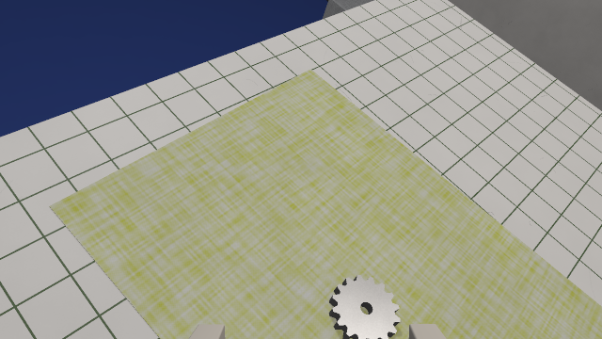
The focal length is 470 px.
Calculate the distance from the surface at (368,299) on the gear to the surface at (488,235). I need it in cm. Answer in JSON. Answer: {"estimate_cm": 12.2}
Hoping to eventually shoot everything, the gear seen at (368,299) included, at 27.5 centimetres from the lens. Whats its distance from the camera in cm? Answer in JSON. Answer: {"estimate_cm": 28.2}
